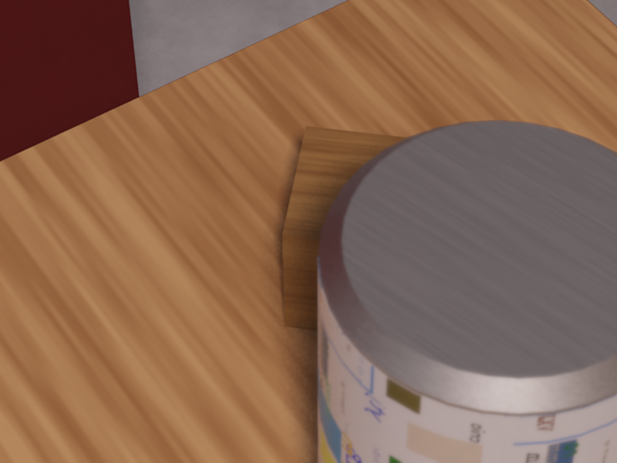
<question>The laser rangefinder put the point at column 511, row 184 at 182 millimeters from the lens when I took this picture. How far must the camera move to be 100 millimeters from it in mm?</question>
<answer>82 millimeters.</answer>
